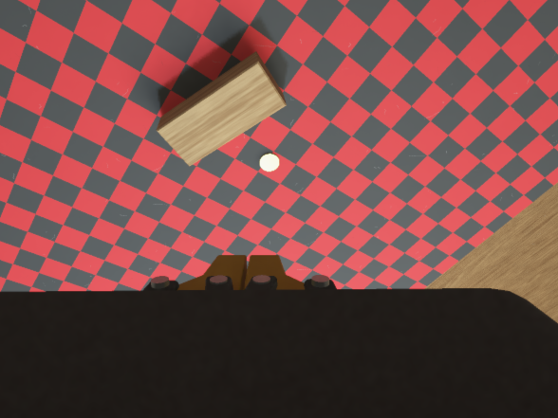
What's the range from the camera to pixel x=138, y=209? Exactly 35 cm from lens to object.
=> 35 cm.
